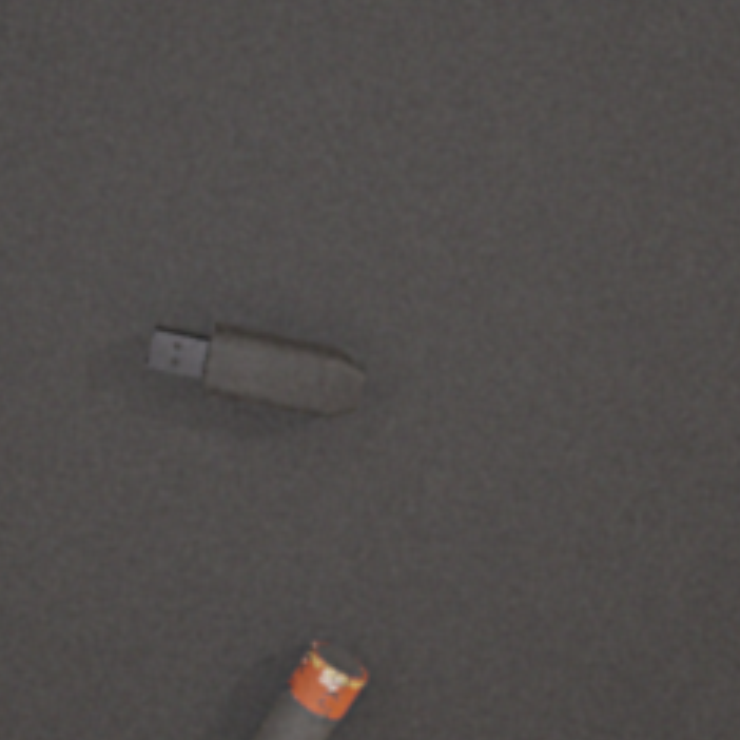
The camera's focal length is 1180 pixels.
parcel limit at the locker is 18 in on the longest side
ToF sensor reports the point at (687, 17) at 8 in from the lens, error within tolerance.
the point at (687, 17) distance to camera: 8 in
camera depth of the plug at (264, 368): 8 in
